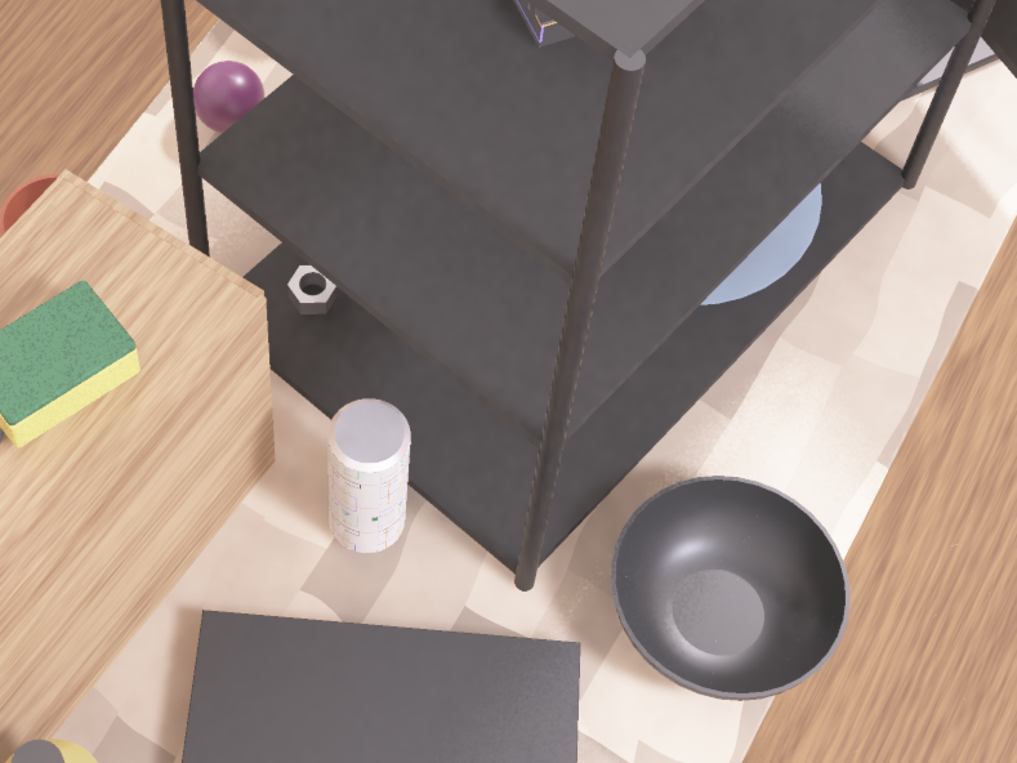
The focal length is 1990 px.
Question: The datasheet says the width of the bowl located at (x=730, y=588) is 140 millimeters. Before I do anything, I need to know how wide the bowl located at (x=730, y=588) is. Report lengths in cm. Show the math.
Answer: Physical size ≈ 14.0 cm (given)
So the width is 14.0 cm.
